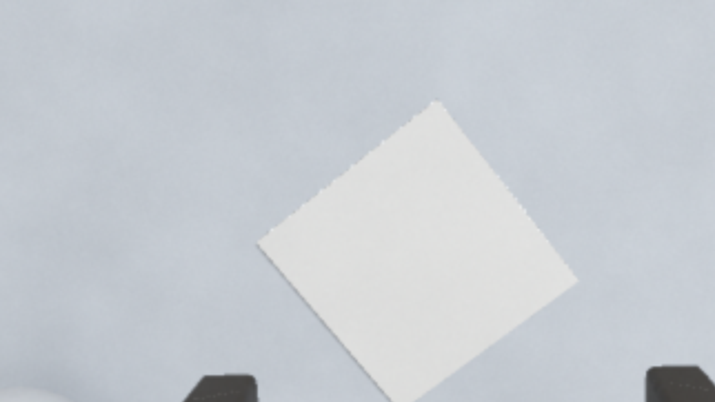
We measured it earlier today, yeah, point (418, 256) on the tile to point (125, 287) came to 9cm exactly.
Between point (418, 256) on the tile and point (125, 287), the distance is 9cm.
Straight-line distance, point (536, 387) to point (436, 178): 7cm.
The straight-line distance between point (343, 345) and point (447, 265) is 4cm.
